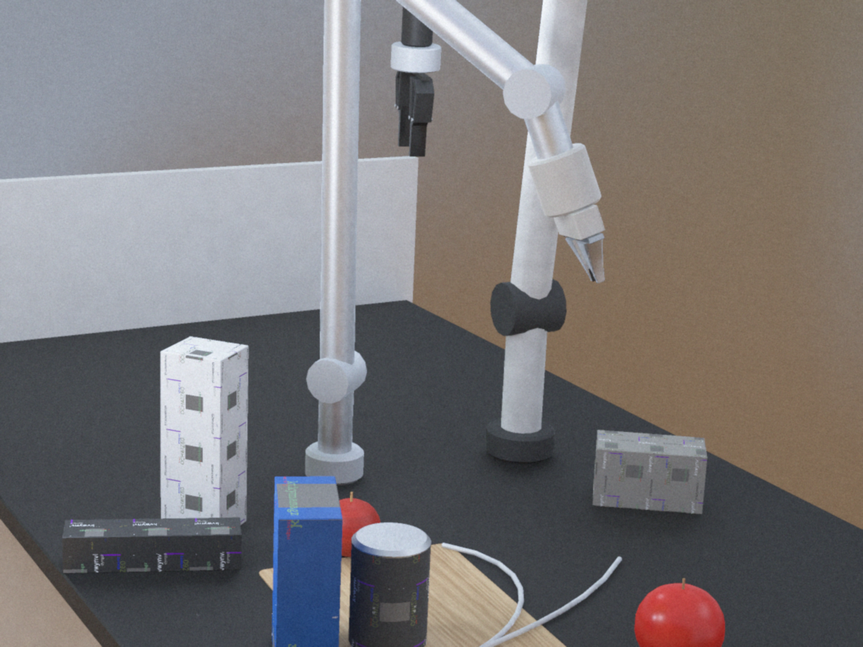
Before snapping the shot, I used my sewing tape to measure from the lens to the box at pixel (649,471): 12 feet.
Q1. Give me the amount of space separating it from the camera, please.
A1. Depth: 12 feet.

